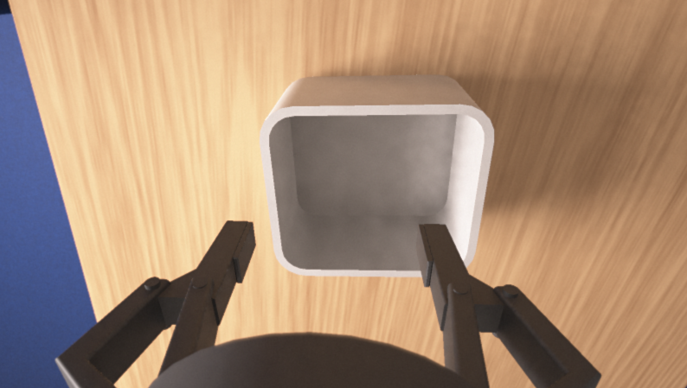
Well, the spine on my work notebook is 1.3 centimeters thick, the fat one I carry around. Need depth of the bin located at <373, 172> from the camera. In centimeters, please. 34.6
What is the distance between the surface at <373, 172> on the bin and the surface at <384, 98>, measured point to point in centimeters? 10.4
